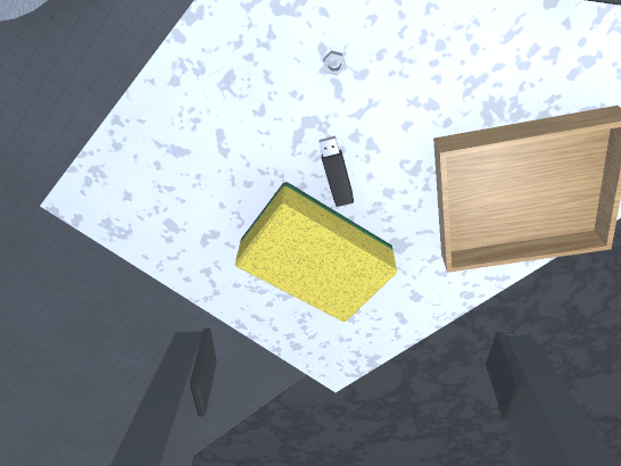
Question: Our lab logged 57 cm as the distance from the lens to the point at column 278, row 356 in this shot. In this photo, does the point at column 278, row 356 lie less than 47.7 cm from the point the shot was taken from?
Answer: no

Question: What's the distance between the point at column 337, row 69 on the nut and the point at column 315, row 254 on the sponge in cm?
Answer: 15.5 cm

